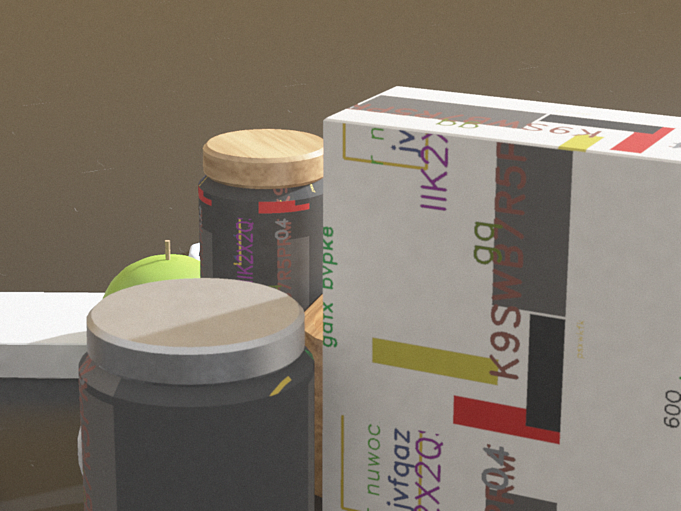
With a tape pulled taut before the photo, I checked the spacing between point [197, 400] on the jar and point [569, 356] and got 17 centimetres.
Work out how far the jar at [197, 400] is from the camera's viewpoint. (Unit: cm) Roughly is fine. 82 centimetres.
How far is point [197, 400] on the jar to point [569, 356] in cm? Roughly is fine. 17 centimetres.
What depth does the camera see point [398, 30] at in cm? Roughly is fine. 253 centimetres.
